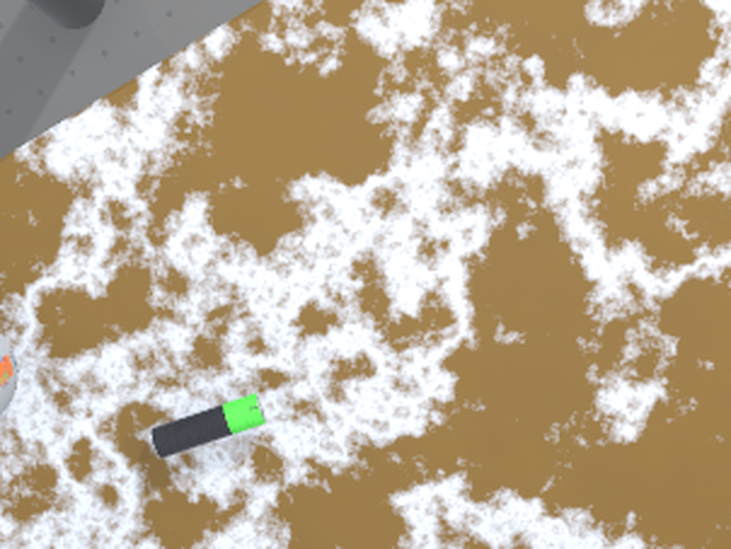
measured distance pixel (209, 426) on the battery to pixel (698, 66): 26.6 cm
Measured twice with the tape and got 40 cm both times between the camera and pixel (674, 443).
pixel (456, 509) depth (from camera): 38.9 cm
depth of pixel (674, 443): 40 cm
